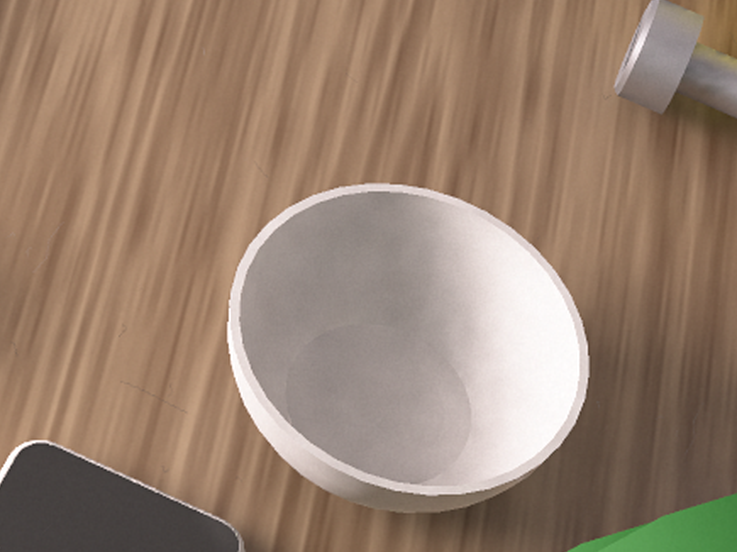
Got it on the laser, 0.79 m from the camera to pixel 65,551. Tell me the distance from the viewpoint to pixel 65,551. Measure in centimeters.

79 centimeters

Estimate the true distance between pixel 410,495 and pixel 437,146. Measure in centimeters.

About 17.4 centimeters

